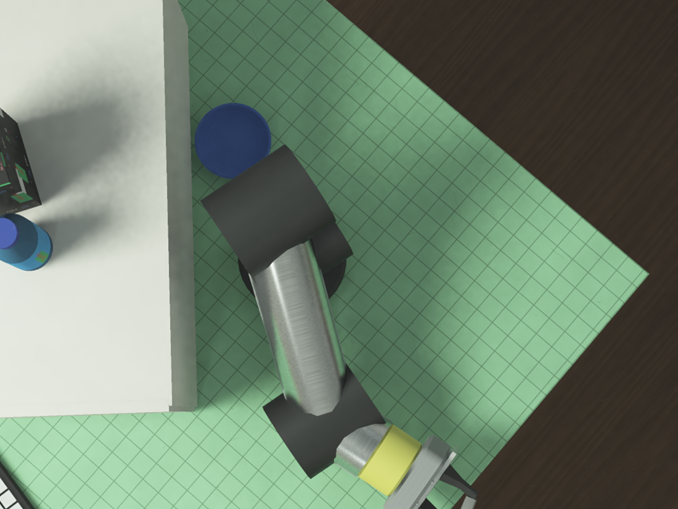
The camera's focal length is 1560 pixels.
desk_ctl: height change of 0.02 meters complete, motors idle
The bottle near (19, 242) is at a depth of 1.6 meters.
